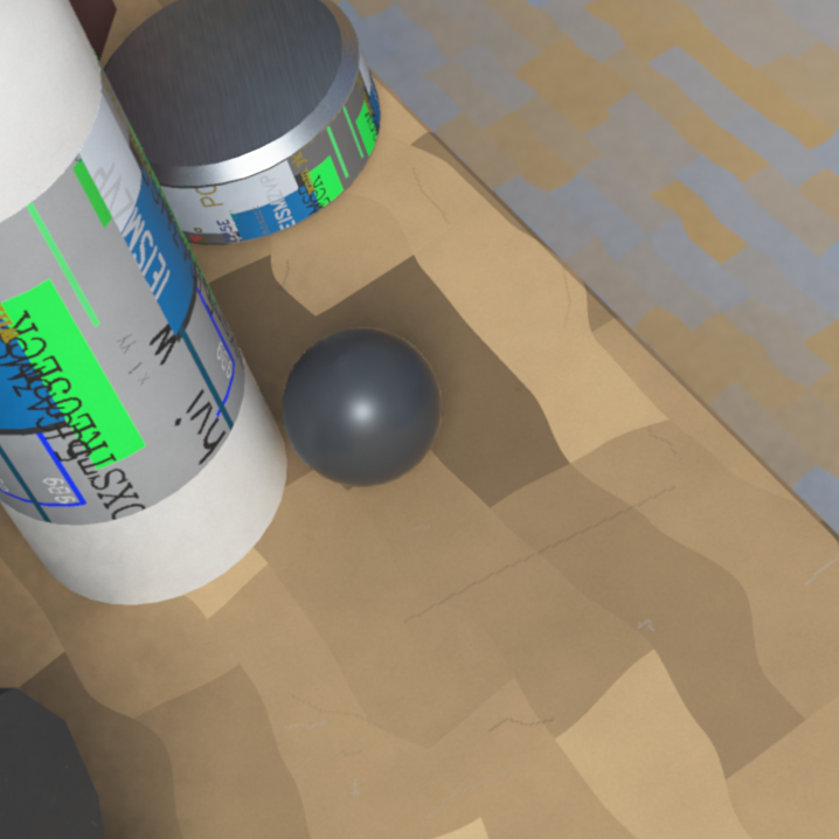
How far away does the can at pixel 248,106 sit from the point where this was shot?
64.7 centimeters.

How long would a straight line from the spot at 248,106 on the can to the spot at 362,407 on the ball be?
12.5 centimeters.

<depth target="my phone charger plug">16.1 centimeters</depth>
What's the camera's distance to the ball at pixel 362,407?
56.4 centimeters.

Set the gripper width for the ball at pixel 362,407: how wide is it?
4.1 centimeters.

